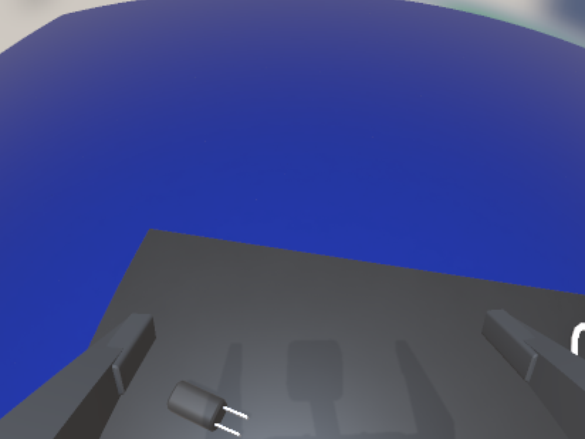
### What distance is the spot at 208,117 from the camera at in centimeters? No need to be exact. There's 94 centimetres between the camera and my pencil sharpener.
Roughly 181 centimetres

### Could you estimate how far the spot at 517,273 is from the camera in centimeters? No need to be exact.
Roughly 114 centimetres

